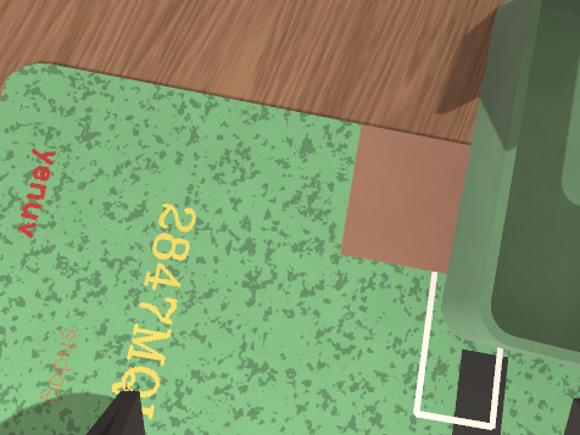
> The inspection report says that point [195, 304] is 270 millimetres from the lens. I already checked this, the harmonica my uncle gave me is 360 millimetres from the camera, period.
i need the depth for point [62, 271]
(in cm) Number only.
27
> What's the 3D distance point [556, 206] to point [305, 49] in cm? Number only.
14.9
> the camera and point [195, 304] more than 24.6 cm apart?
Yes
